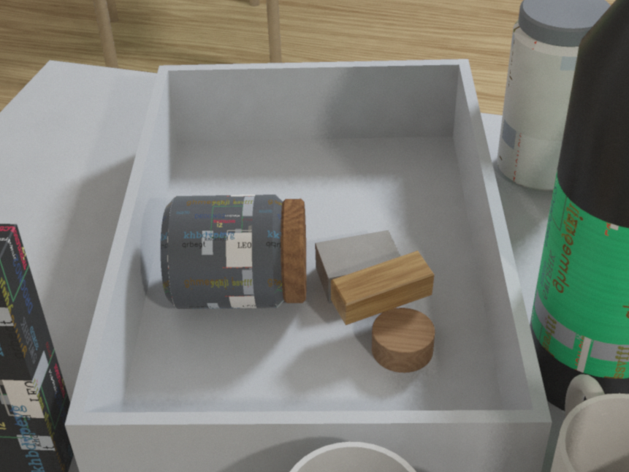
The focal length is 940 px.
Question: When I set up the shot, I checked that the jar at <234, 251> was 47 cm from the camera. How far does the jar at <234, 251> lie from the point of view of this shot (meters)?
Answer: 0.47 meters

